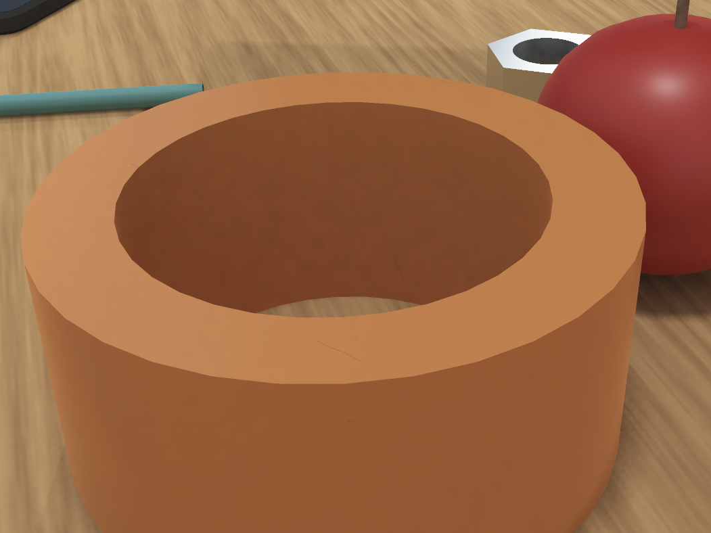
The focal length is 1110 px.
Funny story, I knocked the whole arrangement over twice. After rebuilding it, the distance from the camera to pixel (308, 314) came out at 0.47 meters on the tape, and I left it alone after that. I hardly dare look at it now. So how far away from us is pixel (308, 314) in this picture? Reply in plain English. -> The depth is 0.47 meters.
